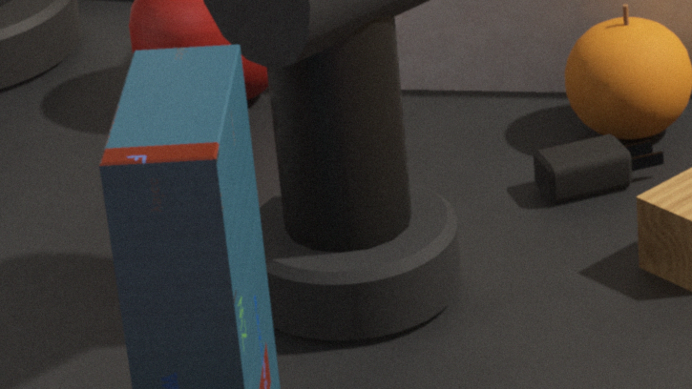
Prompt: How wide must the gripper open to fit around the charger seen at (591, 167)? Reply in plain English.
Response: I'd say 26 millimetres.

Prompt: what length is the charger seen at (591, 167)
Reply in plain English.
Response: It's 59 millimetres long.

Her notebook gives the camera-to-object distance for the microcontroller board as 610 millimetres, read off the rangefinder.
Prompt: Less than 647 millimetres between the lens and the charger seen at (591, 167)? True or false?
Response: false

